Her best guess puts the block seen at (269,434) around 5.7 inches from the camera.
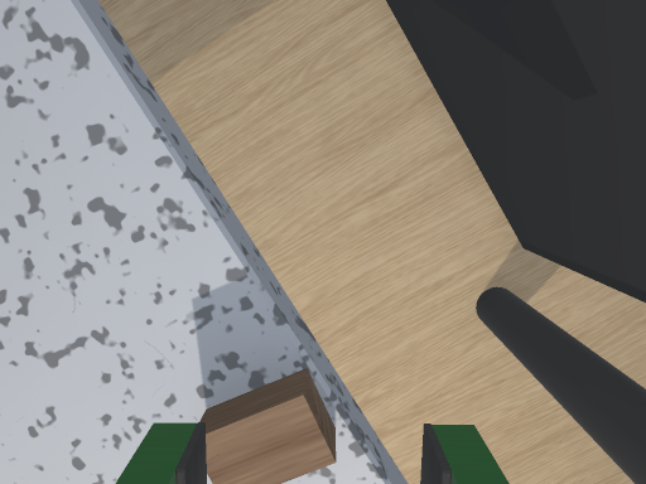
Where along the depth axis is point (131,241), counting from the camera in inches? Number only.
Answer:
7.3
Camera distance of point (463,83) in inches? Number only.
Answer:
30.8
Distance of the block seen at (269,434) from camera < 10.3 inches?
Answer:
Yes
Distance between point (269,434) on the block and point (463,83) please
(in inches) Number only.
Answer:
29.3
